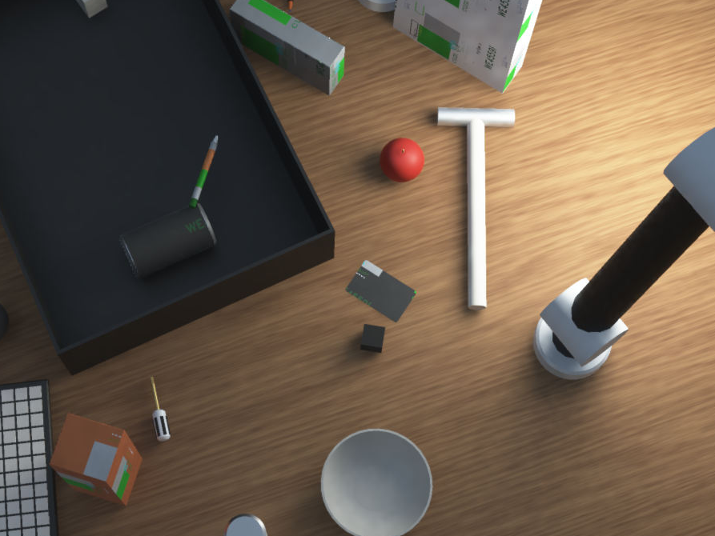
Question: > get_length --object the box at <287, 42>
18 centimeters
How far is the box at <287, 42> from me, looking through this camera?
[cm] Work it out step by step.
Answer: True size ~ 18.0 cm (as stated)
Edge pixels: (229, 8), (343, 75)
Size in pixels = sqrt((343 - 229)**2 + (75 - 8)**2) = 132 px
Focal length ~ 1480 px
Depth = focal length * true size / size in pixels = 1480 * 18.0 / 132 = 201.8 cm
